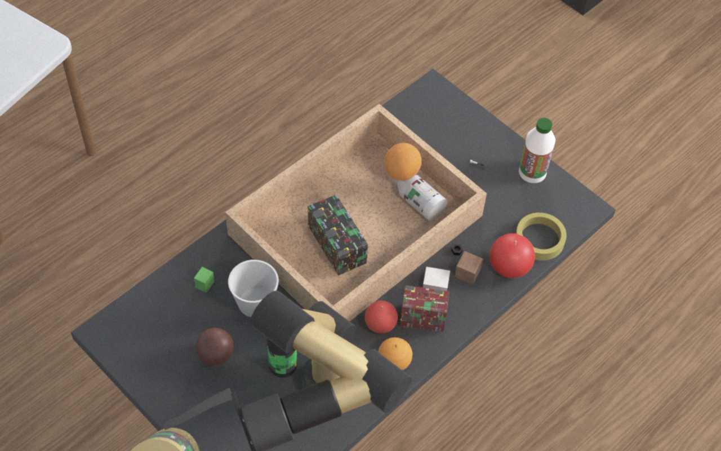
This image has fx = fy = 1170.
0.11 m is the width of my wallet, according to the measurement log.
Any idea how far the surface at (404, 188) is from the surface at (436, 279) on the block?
0.2 m

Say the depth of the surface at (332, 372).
2.01 m

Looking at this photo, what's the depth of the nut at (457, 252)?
2.24 m

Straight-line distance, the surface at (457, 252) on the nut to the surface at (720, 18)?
2.01 m

